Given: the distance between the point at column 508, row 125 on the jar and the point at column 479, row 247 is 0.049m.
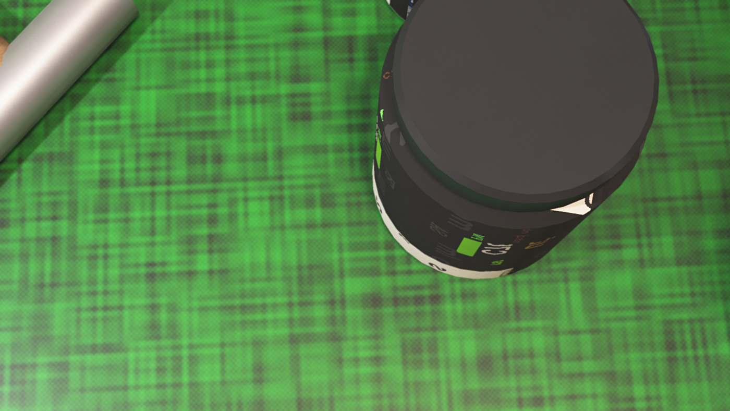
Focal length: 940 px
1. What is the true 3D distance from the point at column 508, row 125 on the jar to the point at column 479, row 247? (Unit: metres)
0.049m
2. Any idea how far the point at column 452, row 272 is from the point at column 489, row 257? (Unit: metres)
0.034m
